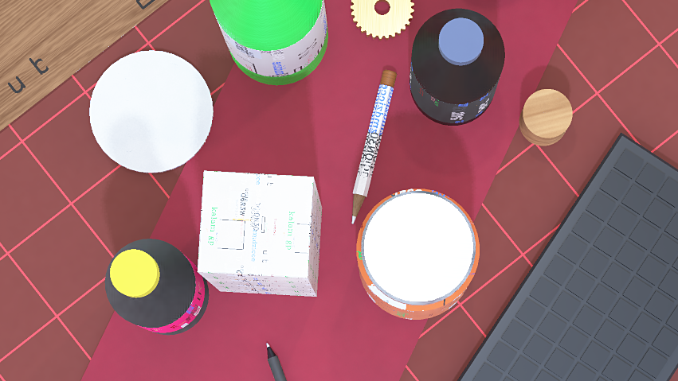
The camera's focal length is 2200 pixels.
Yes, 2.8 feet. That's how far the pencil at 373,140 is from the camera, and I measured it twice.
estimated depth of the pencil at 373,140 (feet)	2.8
